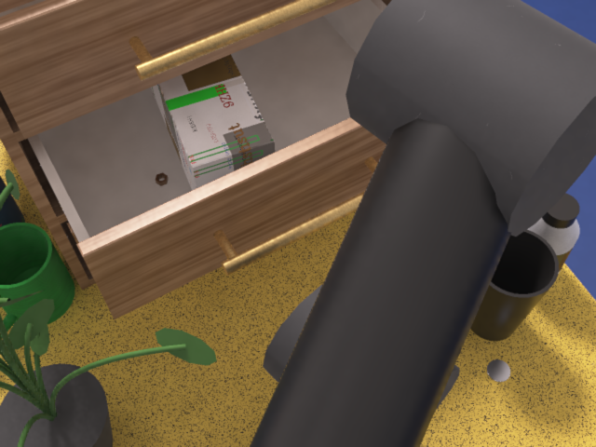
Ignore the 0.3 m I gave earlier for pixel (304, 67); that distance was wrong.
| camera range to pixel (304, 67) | 0.717 m |
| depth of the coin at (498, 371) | 0.67 m |
